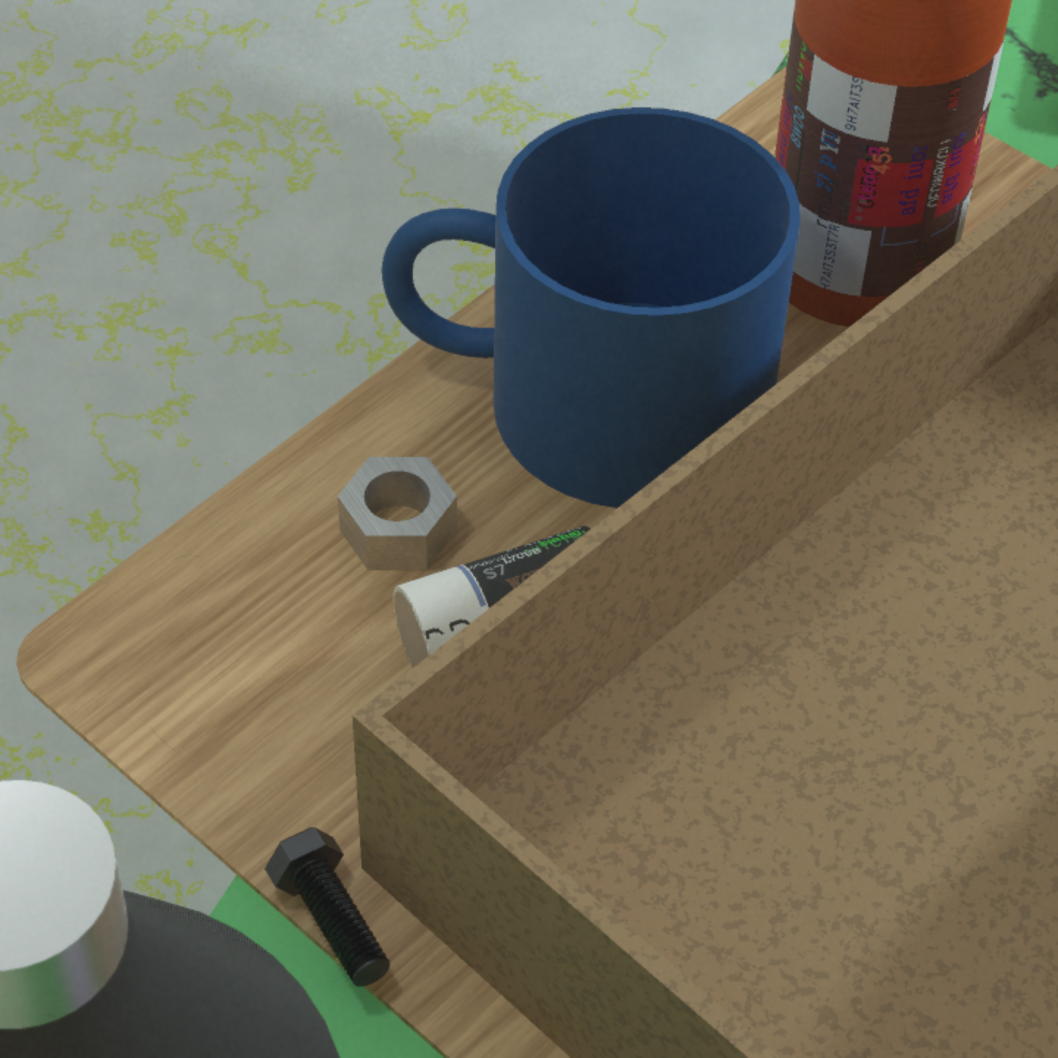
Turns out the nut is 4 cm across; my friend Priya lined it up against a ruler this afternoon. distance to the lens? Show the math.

True span ≈ 4.0 cm (your figure)
Edges: (340, 513), (456, 513)
Span in pixels = 456 − 340 = 116 px
Focal length ≈ 2420 px
Depth = focal length × true span / span in pixels = 2420 × 4.0 / 116 = 83.4 cm
